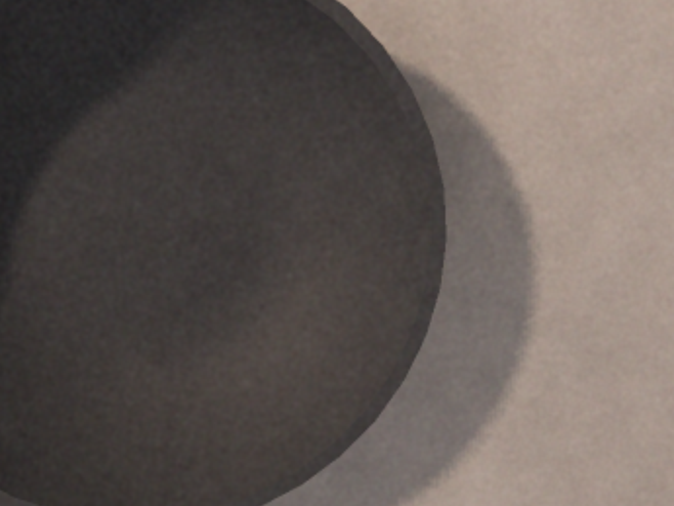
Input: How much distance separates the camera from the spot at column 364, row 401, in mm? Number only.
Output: 171
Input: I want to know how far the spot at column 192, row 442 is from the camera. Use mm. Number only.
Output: 178
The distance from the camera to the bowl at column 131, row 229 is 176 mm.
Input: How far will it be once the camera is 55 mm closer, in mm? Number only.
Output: 121
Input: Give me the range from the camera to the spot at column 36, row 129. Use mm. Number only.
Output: 166
